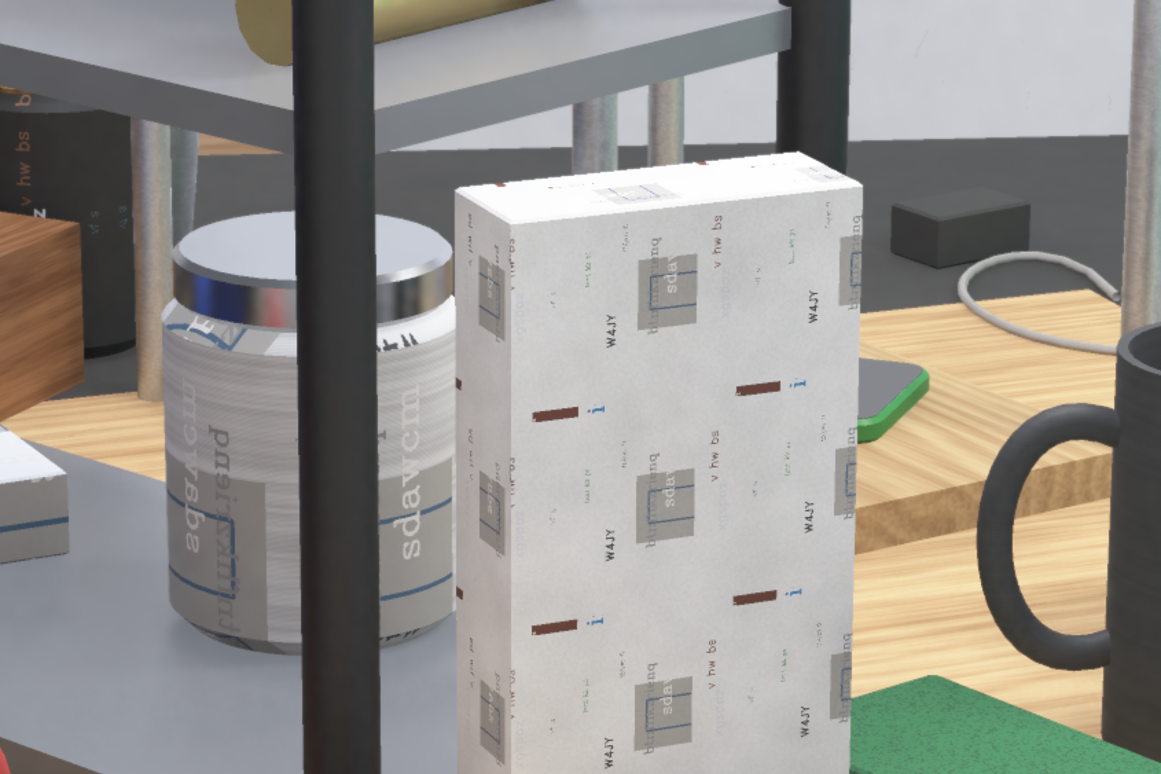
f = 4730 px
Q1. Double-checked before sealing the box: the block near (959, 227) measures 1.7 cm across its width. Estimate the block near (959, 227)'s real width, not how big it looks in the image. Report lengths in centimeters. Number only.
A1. 1.7

